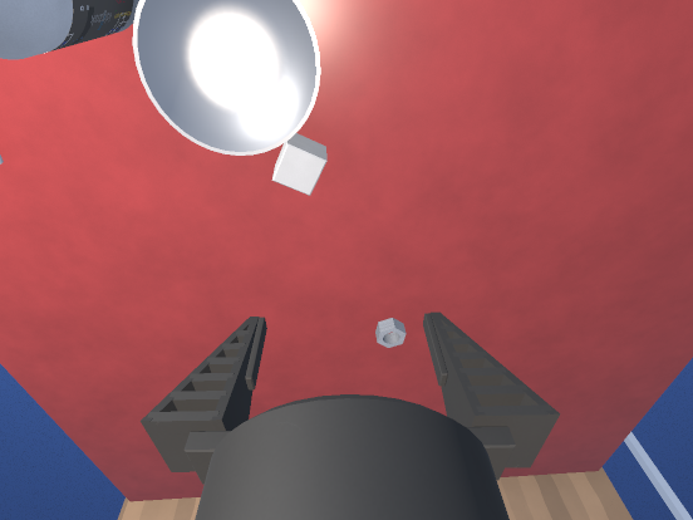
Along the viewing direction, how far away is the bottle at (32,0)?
roughly 15.6 centimetres
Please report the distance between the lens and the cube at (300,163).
roughly 29.5 centimetres
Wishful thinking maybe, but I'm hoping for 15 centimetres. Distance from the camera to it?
roughly 29.5 centimetres
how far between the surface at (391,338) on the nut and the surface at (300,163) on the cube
roughly 26.3 centimetres
